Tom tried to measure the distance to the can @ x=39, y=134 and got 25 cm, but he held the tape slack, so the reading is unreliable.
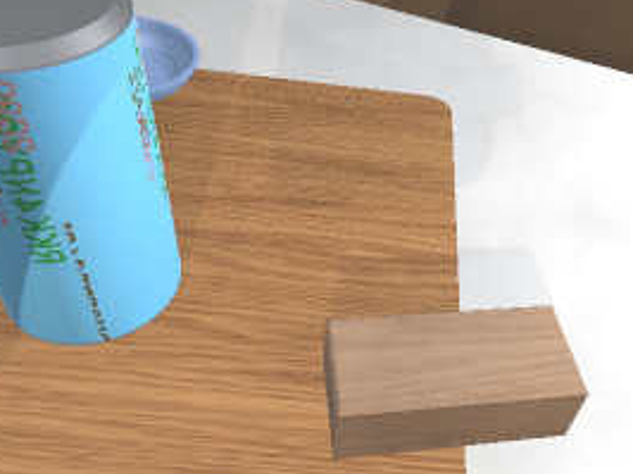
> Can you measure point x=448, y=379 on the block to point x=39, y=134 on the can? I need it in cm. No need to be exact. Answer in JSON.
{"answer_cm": 14}
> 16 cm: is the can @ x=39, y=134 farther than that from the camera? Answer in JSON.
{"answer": true}
